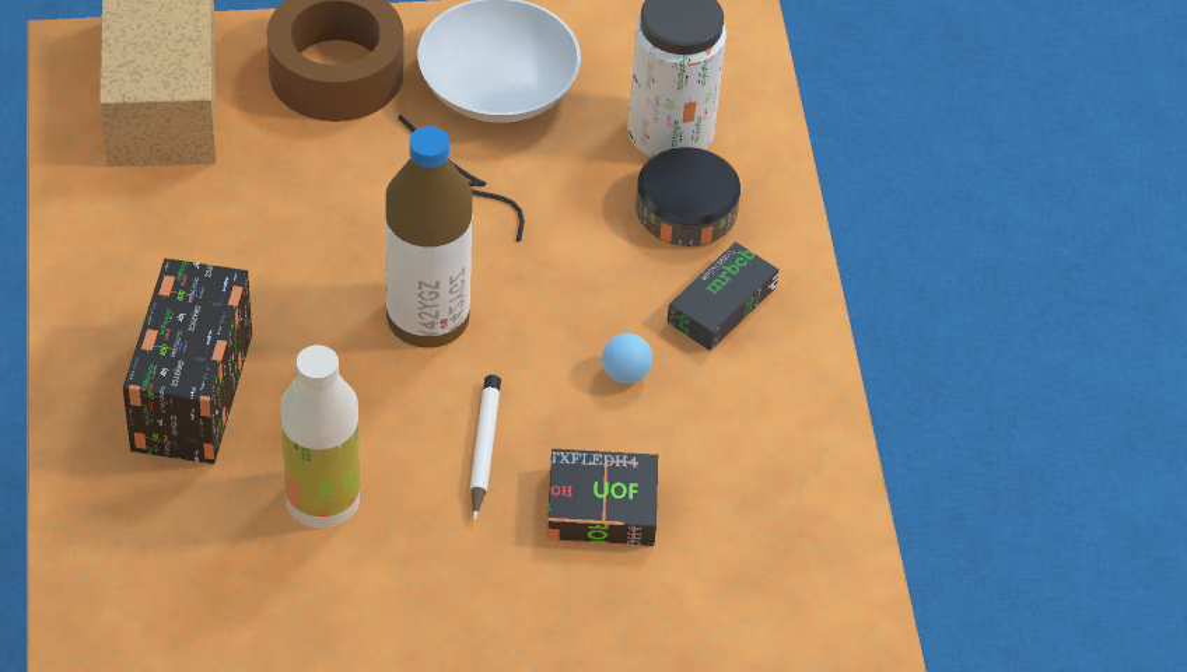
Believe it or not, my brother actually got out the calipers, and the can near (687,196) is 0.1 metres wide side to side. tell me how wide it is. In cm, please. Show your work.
Real size = 10.0 cm (your figure)
No estimate is needed, so the answer is 10.0 cm.
